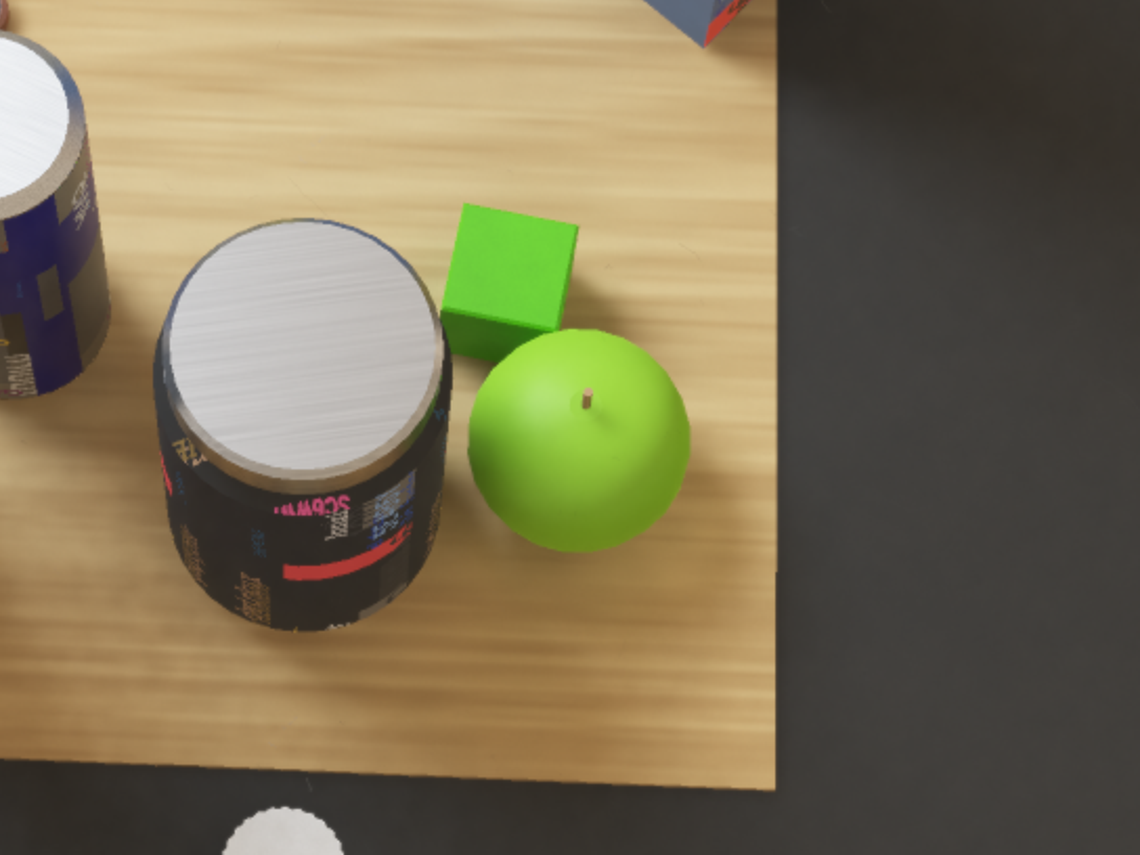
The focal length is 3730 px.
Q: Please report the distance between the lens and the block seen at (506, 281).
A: 102.4 cm
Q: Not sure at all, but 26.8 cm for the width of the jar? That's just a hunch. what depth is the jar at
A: 90.9 cm
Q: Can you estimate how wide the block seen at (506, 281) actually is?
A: 3.2 cm
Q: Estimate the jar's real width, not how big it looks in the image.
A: 7.2 cm
